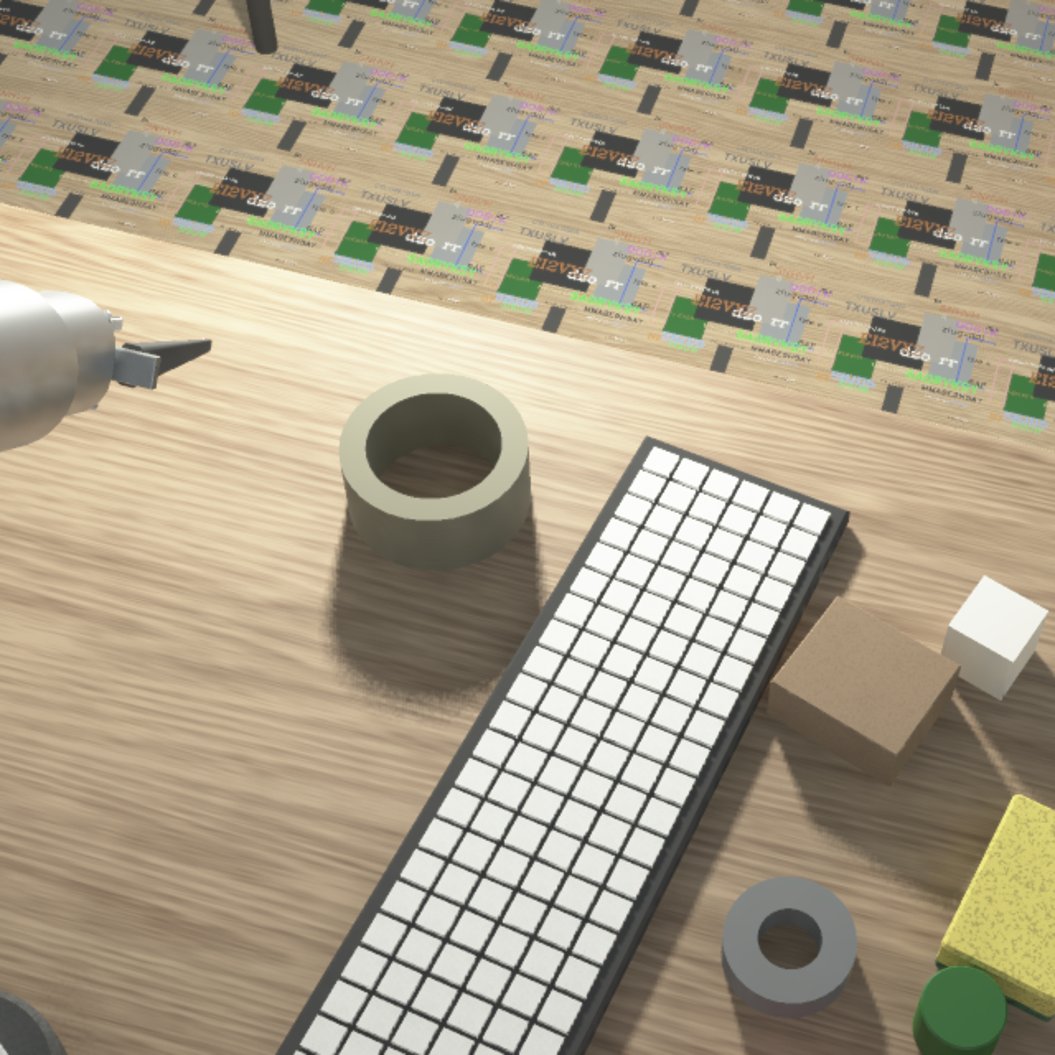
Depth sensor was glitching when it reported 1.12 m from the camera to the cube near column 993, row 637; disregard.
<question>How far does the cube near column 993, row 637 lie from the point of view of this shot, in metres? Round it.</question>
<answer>1.01 m</answer>
